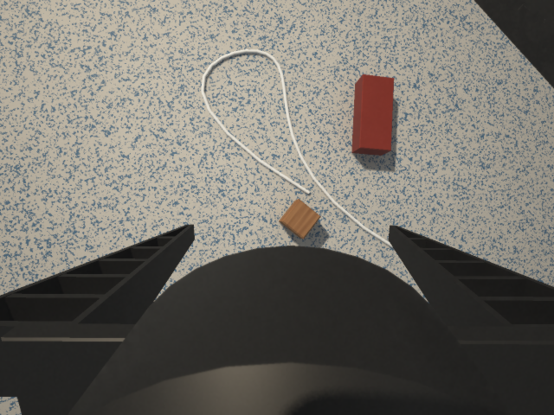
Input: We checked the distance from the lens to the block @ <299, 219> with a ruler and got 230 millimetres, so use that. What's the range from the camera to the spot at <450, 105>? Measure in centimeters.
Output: 26.7cm
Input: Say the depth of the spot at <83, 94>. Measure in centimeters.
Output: 23.9cm
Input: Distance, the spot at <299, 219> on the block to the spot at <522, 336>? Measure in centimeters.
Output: 17.7cm
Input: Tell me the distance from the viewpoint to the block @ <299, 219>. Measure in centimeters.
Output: 23cm
